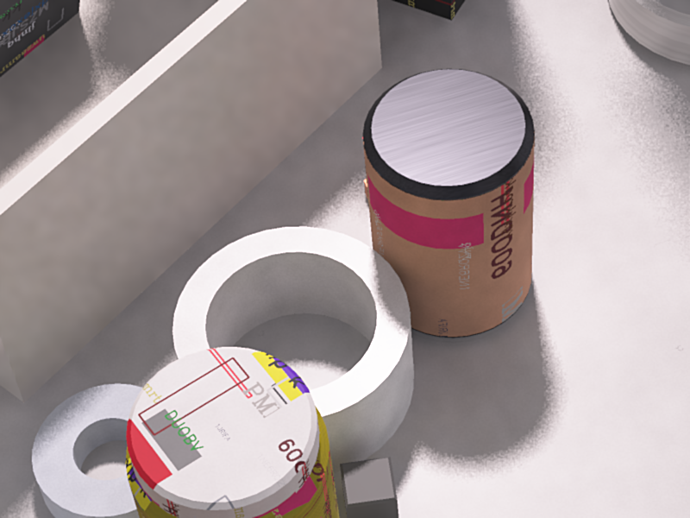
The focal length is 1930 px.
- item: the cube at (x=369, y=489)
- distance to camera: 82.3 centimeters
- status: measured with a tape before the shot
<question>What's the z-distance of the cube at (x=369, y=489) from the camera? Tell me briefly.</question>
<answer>The stated value is 82.3 centimeters.</answer>
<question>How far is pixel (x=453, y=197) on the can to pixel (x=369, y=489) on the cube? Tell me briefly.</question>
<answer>13 centimeters</answer>
